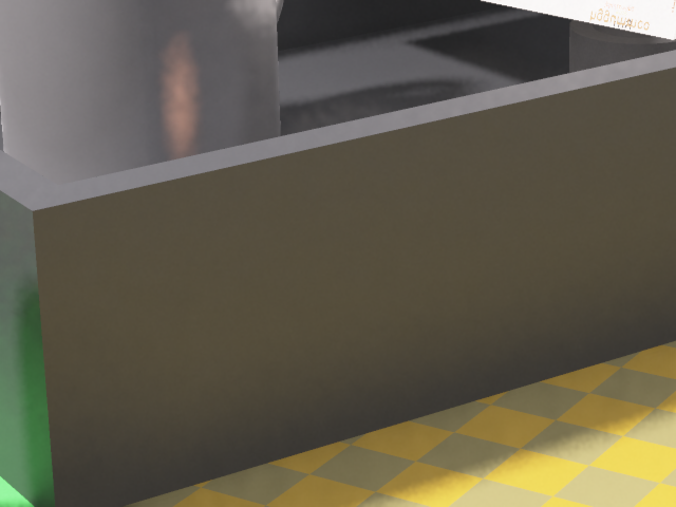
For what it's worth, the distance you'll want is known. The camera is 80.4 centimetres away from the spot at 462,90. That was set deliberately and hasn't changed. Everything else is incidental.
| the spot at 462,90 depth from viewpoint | 80.4 centimetres |
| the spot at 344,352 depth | 54.4 centimetres |
